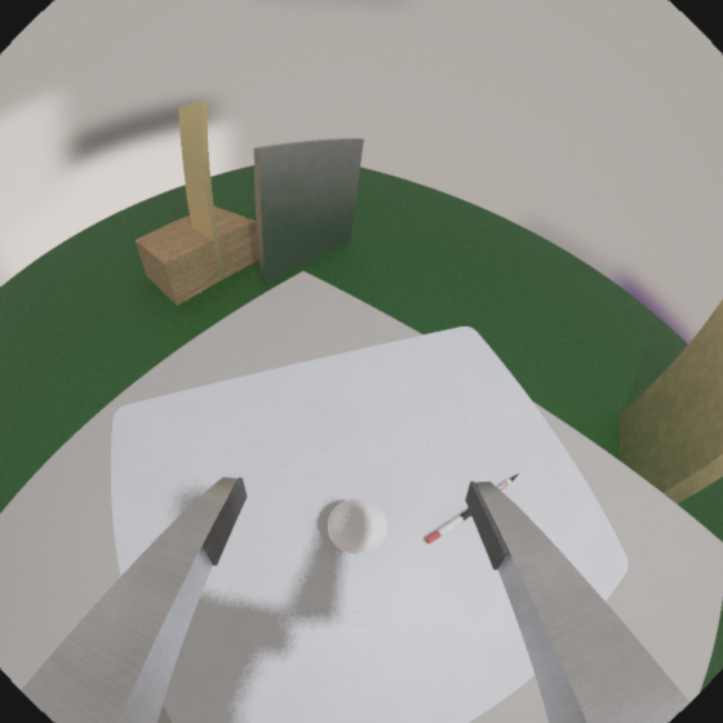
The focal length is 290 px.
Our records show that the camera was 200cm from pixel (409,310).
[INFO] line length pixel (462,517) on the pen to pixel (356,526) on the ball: 12.3cm.
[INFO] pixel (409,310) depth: 200cm.
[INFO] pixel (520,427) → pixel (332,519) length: 27.7cm.
